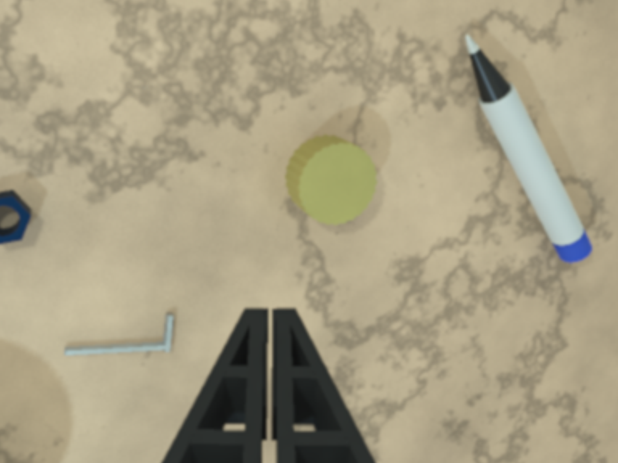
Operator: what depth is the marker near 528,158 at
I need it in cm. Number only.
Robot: 35.3
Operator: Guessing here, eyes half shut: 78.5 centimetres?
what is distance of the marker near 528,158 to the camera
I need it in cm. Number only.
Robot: 35.3
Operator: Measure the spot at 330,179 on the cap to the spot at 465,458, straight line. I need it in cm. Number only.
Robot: 21.2
